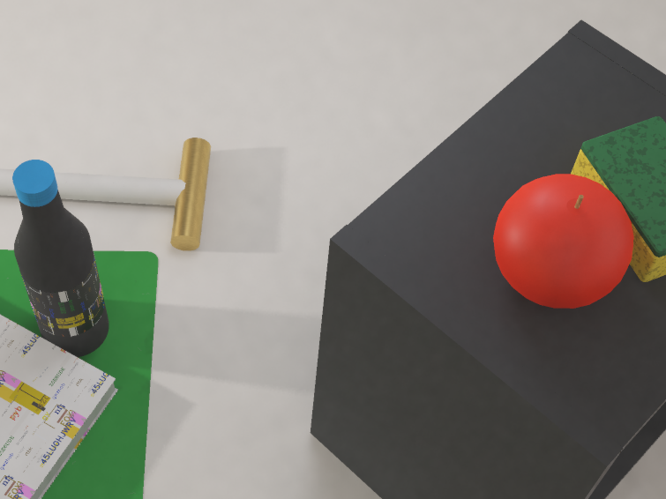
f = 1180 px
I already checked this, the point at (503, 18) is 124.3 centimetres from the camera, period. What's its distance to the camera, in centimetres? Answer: 124.3 centimetres.
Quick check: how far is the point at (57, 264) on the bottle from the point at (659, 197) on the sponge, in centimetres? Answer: 44 centimetres
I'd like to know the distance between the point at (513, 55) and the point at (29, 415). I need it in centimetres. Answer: It comes to 60.8 centimetres.
